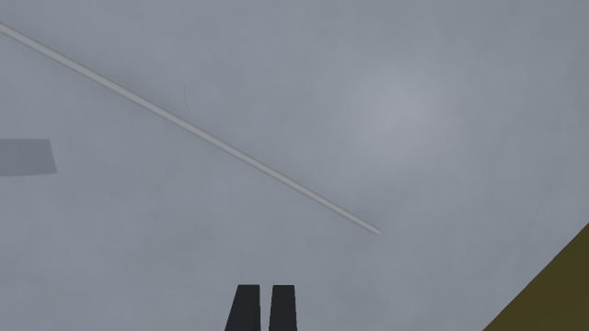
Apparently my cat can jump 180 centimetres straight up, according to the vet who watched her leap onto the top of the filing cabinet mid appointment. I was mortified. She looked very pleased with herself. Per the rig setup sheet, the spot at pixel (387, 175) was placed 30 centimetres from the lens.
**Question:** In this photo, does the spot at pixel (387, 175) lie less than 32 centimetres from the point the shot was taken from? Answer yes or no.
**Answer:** Yes.

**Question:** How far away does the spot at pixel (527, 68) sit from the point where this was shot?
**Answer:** 30.8 centimetres.

